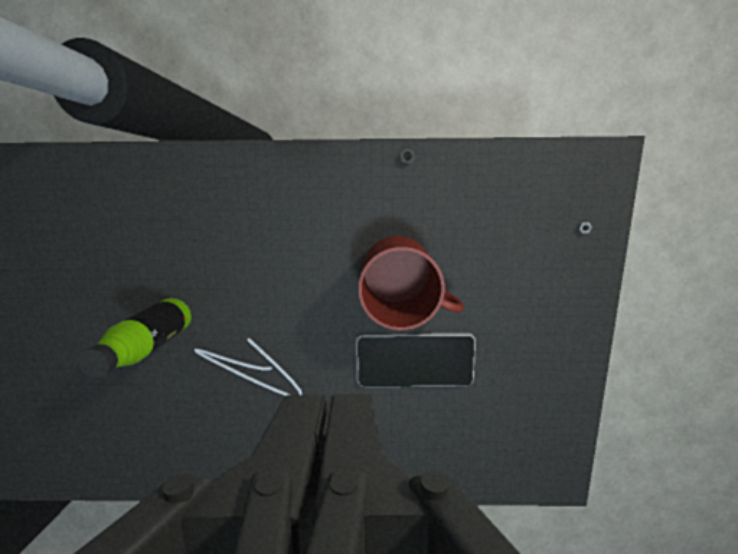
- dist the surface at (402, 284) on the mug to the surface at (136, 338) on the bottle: 31 centimetres
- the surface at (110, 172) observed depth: 45 centimetres
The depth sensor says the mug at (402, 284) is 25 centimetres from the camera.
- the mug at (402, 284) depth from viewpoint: 25 centimetres
